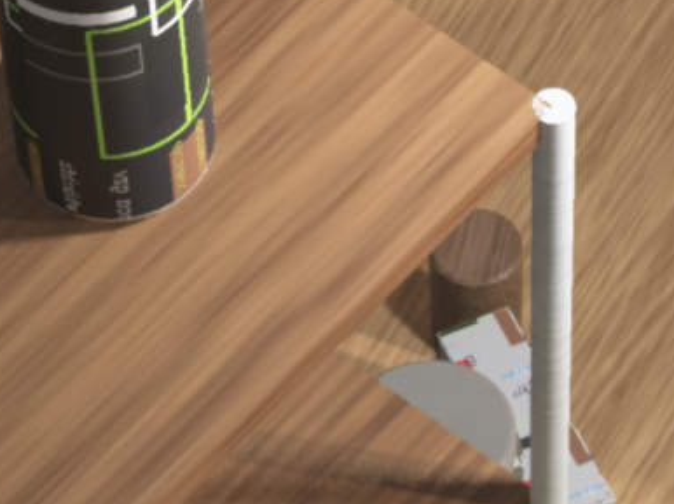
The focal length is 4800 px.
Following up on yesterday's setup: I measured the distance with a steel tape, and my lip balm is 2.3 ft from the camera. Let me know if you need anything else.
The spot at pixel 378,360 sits 5.7 ft from the camera.
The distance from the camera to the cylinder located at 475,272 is 5.6 ft.
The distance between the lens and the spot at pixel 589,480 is 5.4 ft.
